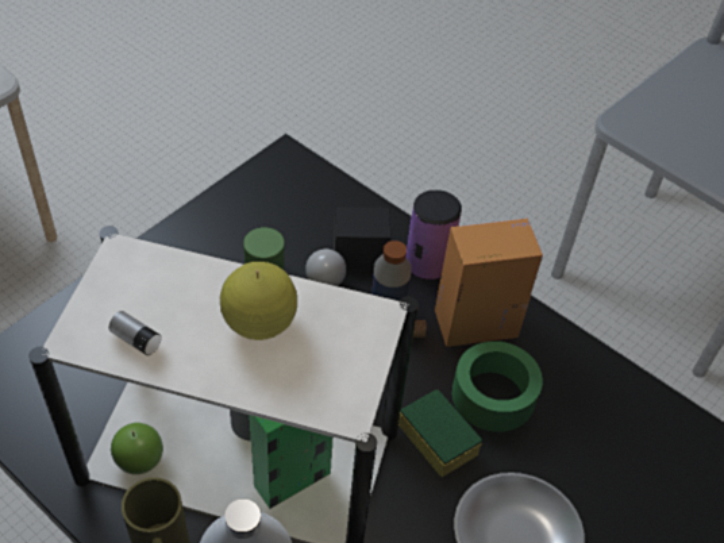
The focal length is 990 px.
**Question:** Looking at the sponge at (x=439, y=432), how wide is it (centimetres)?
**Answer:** 6.8

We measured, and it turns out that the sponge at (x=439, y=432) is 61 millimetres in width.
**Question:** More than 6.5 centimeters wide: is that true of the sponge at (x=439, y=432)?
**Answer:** no

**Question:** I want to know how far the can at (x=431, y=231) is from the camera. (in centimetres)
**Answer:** 120.4

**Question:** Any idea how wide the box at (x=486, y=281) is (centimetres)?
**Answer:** 11.6

